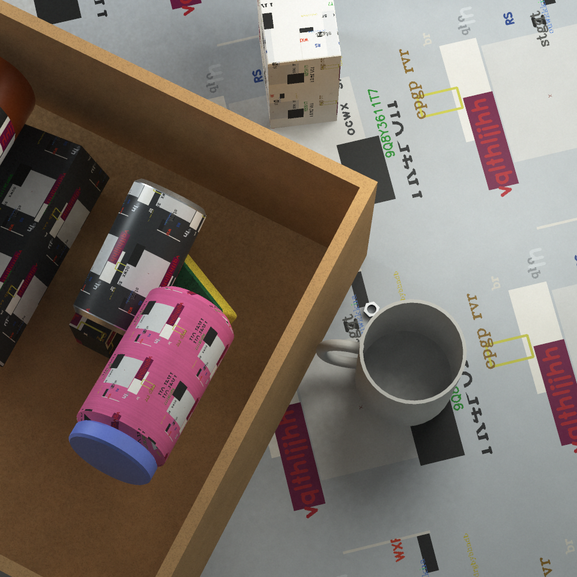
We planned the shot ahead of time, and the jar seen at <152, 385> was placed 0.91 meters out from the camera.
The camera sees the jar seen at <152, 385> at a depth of 0.91 meters.
